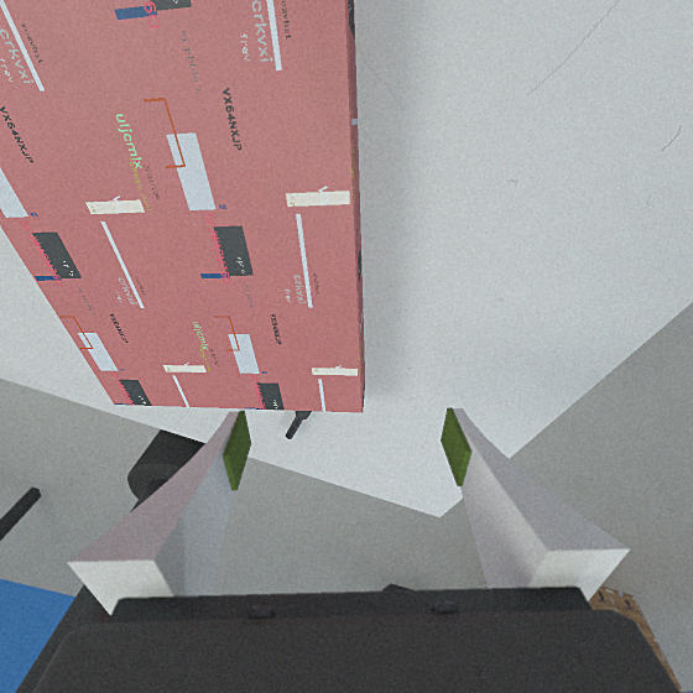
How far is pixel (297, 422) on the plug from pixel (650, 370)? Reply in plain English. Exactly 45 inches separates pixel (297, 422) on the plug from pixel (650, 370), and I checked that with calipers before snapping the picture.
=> It comes to 45 inches.
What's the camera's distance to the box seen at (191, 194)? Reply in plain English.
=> Depth: 4.5 inches.
